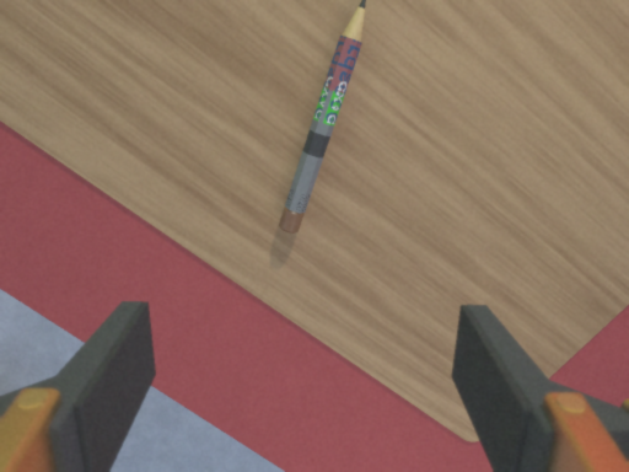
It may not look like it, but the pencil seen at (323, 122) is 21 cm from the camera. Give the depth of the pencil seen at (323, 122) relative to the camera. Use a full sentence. The pencil seen at (323, 122) is at a depth of 21 cm.
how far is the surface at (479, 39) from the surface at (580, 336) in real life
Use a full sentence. The Euclidean distance from the surface at (580, 336) to the surface at (479, 39) measures 15.3 cm.
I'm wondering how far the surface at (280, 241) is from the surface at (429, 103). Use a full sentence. The direct distance between the surface at (429, 103) and the surface at (280, 241) works out to 9 cm.
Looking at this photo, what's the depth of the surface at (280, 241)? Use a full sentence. Along the camera's viewing axis, the surface at (280, 241) is 23.6 cm out.
